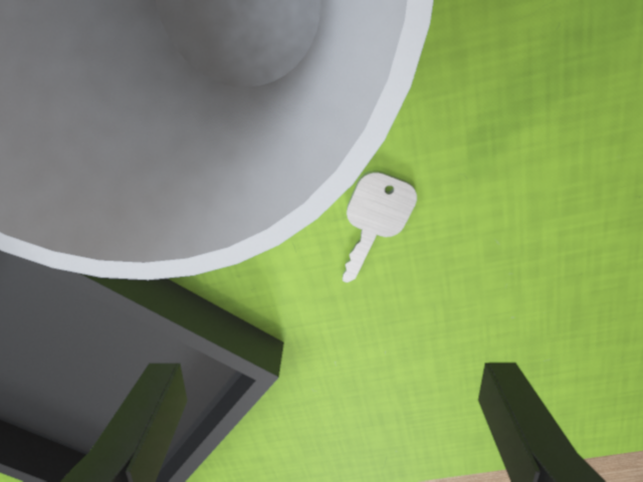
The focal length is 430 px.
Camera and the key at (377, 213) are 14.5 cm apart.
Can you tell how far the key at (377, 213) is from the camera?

14.5 cm.

